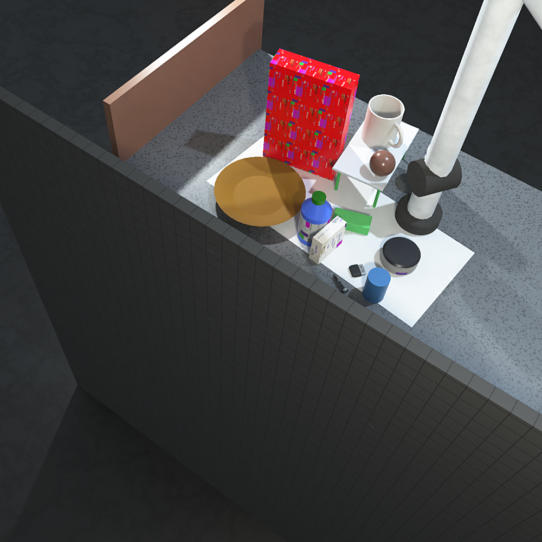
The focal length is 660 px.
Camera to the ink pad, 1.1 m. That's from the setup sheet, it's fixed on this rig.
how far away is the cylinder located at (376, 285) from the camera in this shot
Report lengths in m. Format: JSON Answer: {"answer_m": 1.35}
